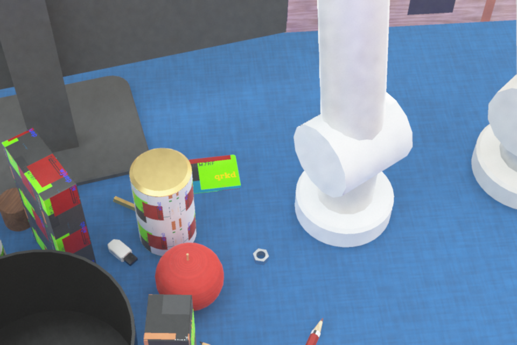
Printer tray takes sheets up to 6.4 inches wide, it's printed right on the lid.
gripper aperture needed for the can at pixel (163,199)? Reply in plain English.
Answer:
Something like 2.5 inches.
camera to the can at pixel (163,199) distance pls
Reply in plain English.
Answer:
About 34.7 inches from the camera.
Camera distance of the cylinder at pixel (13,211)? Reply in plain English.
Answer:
Its depth is about 37.9 inches.
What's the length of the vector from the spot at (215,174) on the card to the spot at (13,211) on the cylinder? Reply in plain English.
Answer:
9.6 inches or so.
